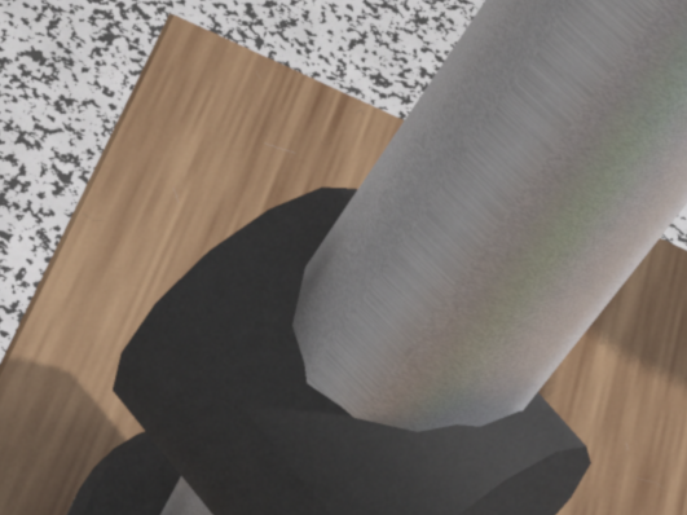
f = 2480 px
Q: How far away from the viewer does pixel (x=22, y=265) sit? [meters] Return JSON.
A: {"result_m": 1.875}
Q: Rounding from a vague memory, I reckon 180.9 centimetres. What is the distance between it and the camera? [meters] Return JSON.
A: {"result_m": 1.875}
